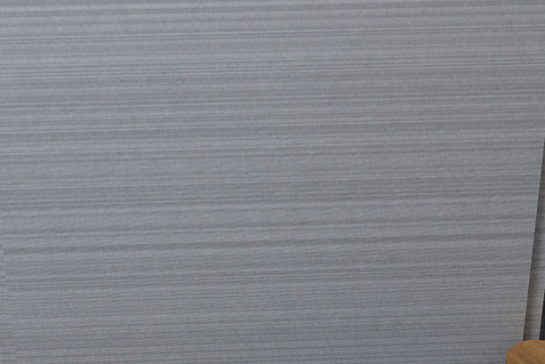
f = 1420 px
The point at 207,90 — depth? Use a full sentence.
The distance between the lens and the point at 207,90 is 559 millimeters.

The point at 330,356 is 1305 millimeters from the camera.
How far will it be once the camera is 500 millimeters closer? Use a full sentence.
That would be 805 millimeters.

